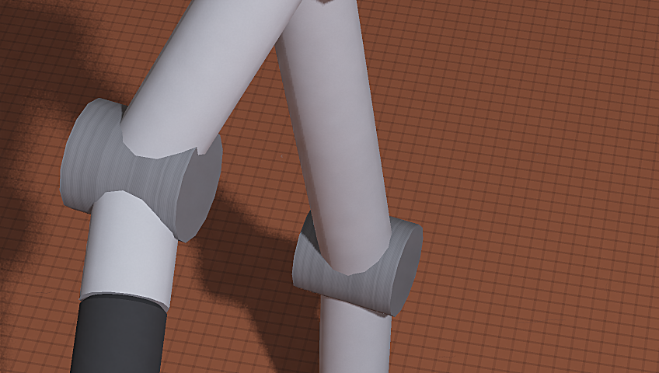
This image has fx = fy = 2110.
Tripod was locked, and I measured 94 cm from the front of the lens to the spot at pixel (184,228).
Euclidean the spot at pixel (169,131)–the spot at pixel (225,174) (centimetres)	52.3
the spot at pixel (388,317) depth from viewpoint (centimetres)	117
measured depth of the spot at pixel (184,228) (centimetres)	94
